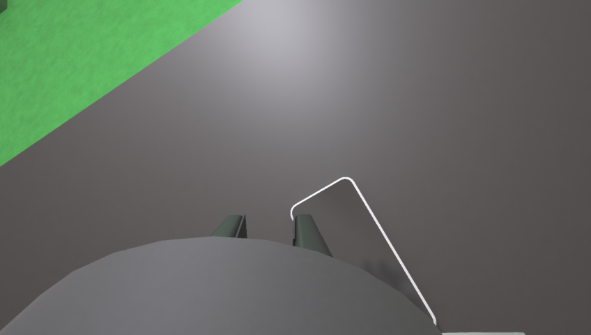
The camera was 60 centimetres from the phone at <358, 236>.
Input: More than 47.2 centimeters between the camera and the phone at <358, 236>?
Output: Yes
